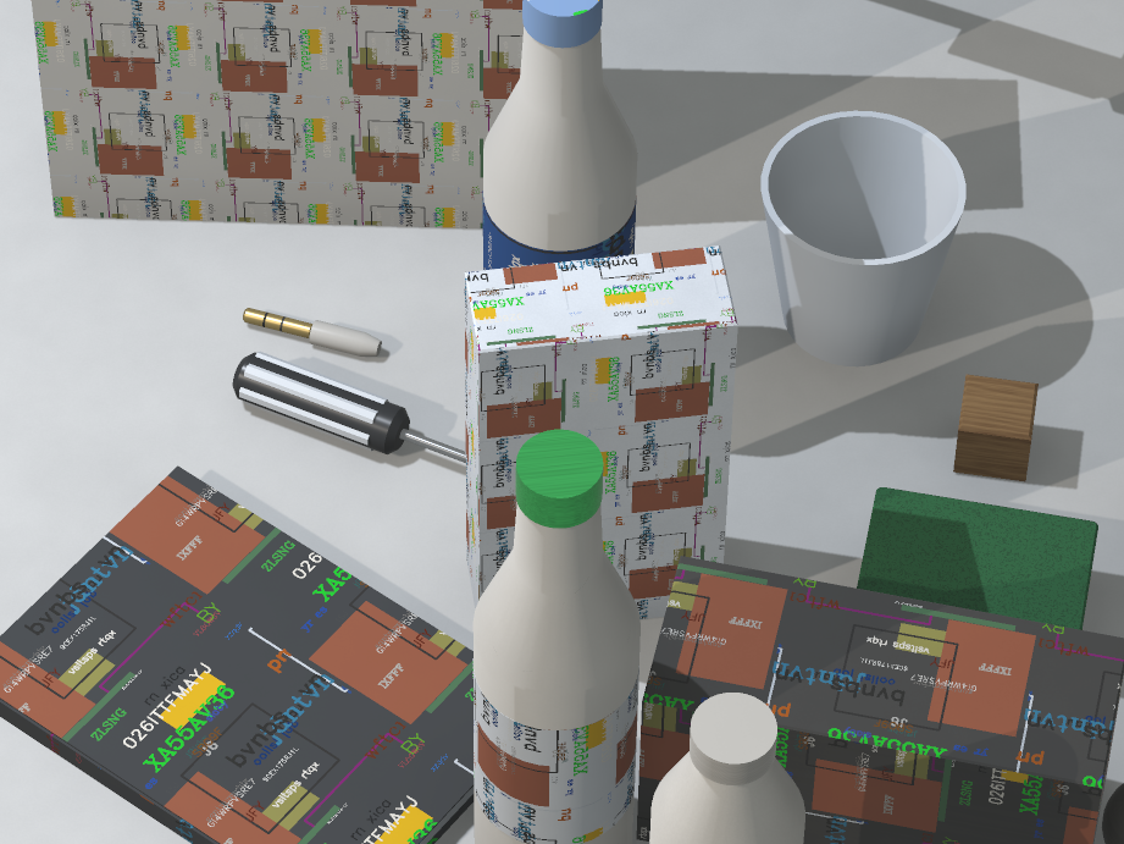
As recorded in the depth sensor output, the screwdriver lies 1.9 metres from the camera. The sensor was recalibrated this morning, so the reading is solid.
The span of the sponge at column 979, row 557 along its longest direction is 0.1 metres.
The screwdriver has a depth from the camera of 1.9 metres.
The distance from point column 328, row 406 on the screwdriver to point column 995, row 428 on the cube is 0.3 metres.
